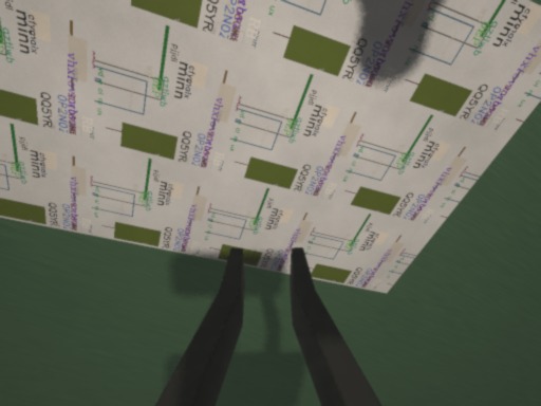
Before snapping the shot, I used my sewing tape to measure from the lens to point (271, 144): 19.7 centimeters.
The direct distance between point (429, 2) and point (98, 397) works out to 46.1 centimeters.
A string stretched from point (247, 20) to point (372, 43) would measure 6.3 centimeters.
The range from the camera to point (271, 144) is 19.7 centimeters.
